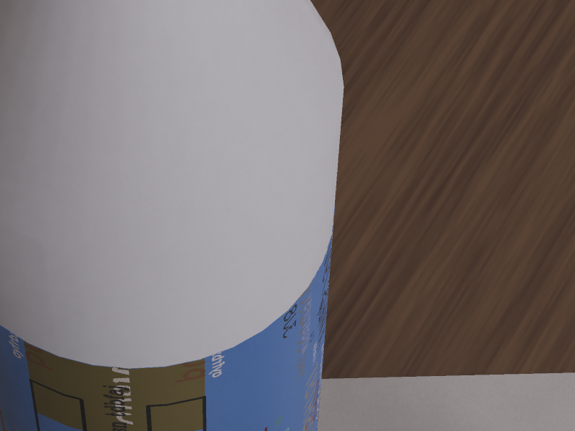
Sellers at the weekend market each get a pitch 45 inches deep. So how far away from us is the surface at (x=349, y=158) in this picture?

22.3 inches.

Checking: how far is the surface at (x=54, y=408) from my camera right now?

14.3 inches.

